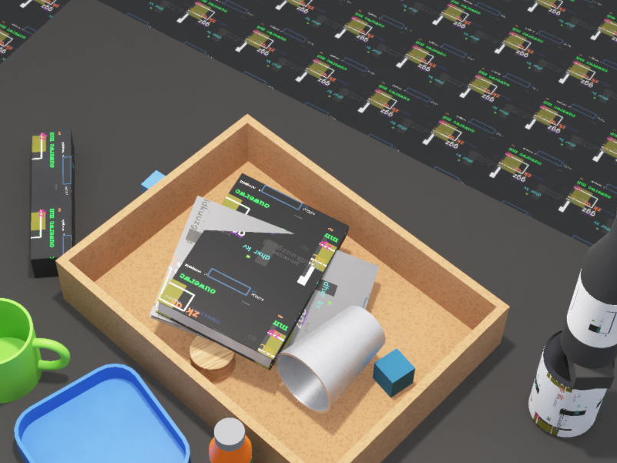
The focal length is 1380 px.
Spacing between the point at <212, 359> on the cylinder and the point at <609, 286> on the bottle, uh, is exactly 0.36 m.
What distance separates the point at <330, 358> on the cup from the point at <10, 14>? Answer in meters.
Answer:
1.54 m
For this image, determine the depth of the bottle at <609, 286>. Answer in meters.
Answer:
1 m
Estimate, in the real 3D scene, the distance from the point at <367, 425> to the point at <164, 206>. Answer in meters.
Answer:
0.28 m
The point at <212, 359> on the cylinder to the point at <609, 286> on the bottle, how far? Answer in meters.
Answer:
0.36 m
